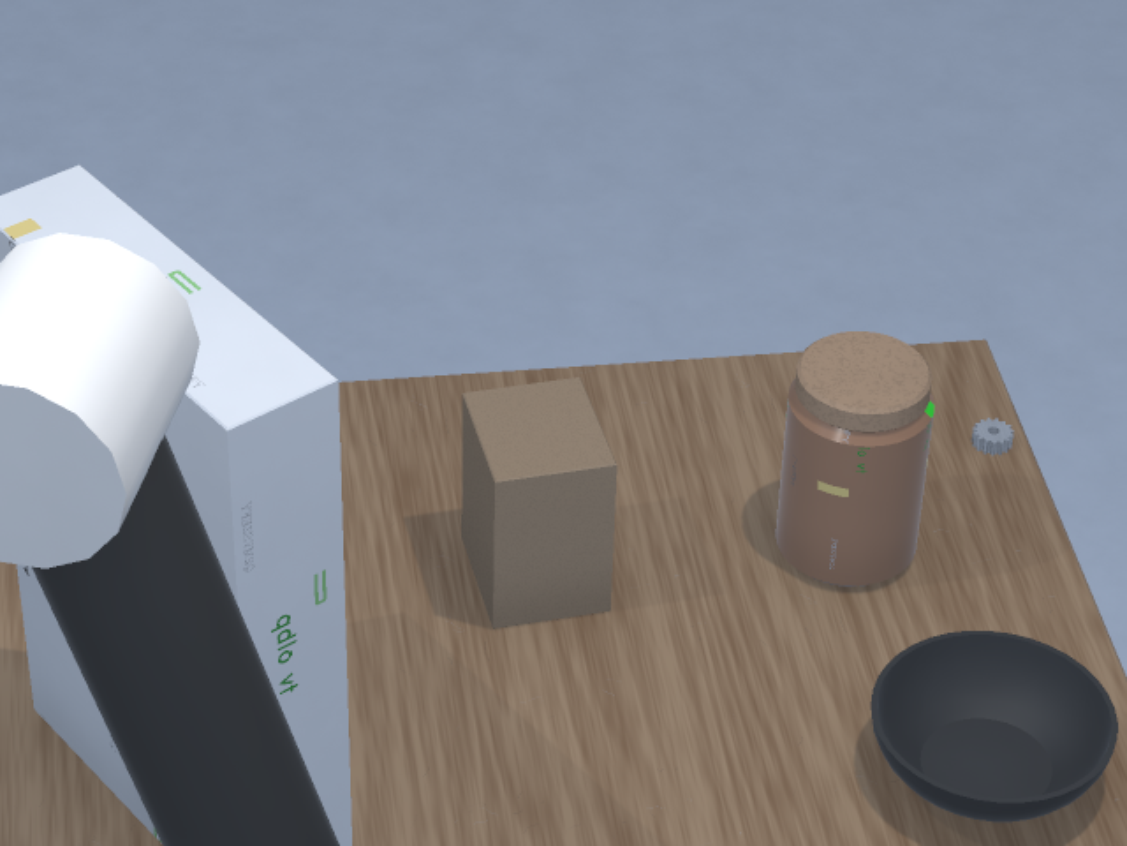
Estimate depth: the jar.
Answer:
148 cm
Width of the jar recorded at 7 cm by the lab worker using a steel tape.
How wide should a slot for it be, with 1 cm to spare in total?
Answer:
8 cm
